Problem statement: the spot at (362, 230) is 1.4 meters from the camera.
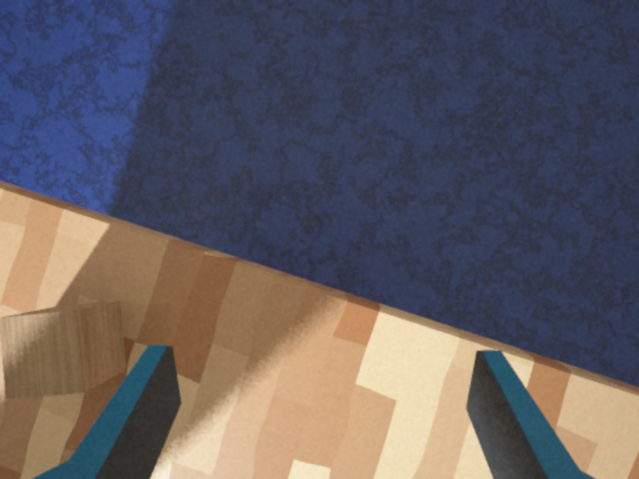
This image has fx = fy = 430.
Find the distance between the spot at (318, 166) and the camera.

1.414 meters

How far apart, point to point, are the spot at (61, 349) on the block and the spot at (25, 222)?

0.12 meters

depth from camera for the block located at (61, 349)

0.275 meters

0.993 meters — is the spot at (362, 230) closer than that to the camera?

No

